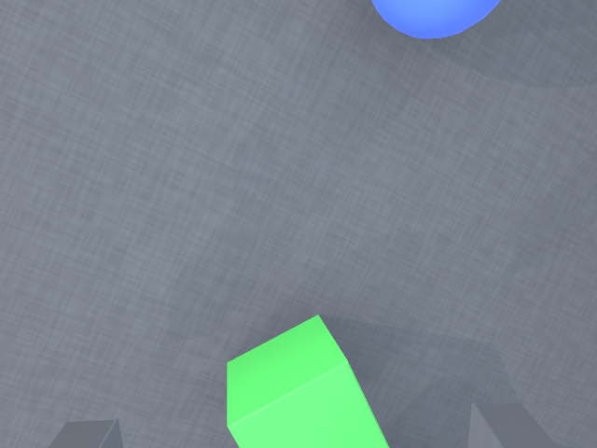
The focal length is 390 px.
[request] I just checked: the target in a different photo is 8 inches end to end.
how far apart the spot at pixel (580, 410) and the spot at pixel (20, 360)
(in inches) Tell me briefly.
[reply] Roughly 9 inches in a straight line.
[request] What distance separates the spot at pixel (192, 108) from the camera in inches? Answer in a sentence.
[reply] The camera is 5 inches from the spot at pixel (192, 108).
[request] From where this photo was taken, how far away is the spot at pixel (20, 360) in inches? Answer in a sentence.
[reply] That's 5 inches.
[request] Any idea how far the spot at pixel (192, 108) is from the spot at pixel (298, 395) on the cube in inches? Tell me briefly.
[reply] About 4 inches apart.
